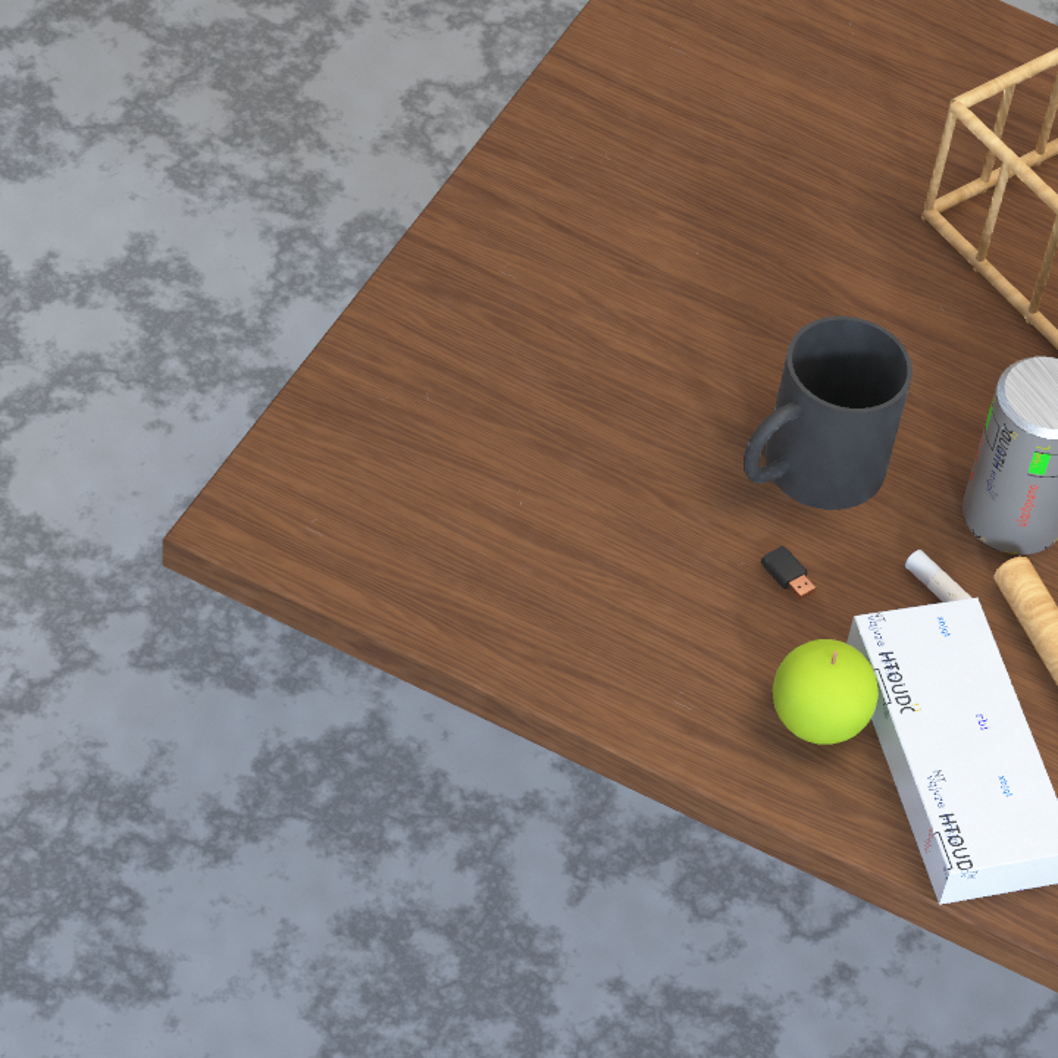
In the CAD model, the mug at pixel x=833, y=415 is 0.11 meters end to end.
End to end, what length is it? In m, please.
0.11 meters

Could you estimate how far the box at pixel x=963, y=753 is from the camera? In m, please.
1.95 meters

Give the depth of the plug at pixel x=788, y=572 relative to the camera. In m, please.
2.04 meters

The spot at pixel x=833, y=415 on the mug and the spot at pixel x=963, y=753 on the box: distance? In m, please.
0.21 meters

